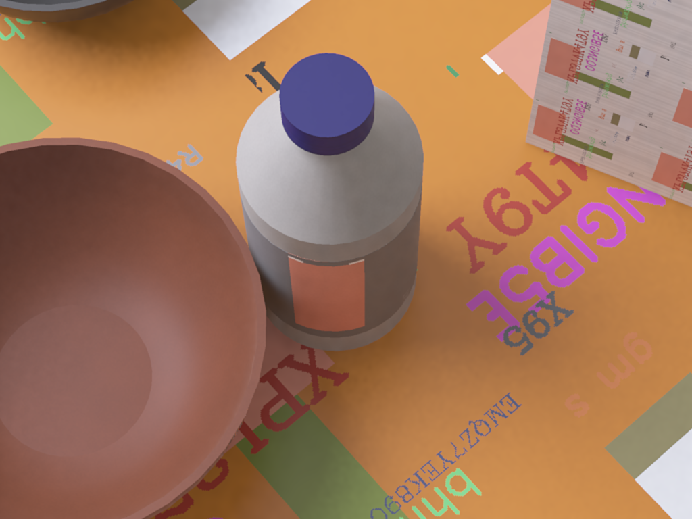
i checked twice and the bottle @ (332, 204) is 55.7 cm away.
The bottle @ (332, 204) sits 55.7 cm from the camera.
